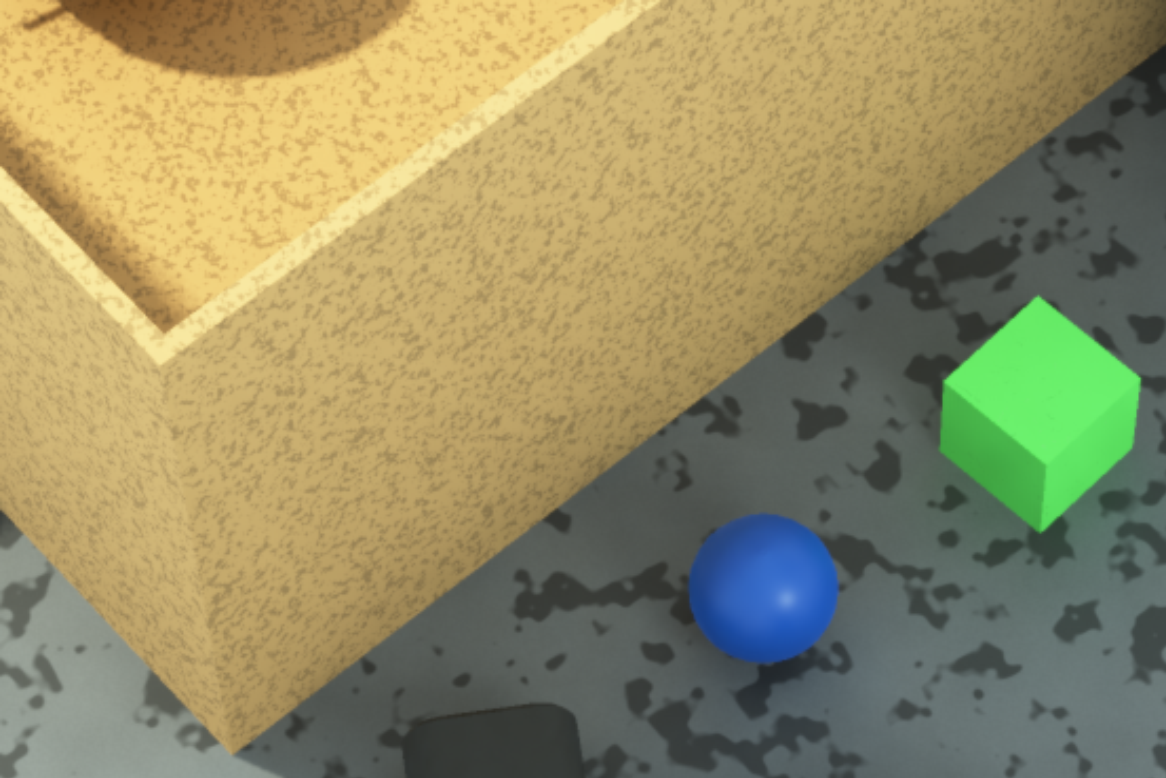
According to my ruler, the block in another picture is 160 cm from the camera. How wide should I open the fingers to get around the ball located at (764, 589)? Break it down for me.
Depth ~ 121.0 cm
Edges: (690, 589), (836, 589)
Size in pixels = 836 - 690 = 146 px
Focal length ~ 5450 px
Physical size = depth * size in pixels / focal length = 121.0 * 146 / 5450 = 3.2 cm
